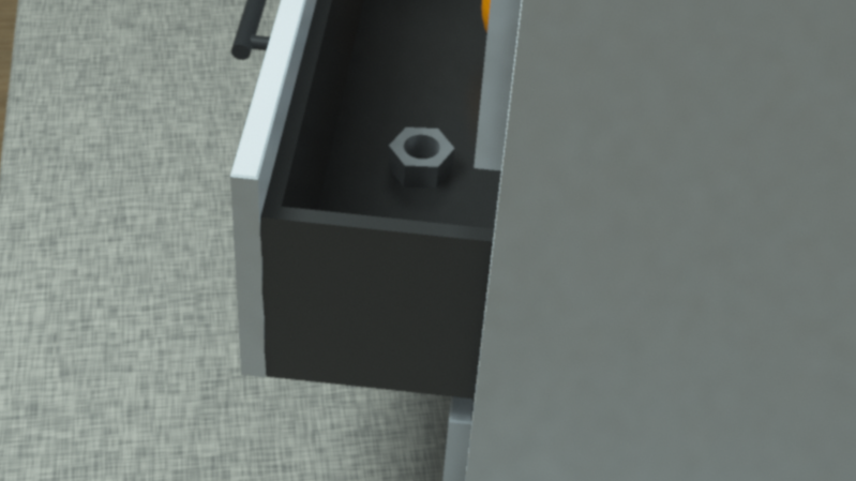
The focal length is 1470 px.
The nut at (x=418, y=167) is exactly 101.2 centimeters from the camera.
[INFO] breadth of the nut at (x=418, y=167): 4.4 centimeters.
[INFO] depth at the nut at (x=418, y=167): 101.2 centimeters.
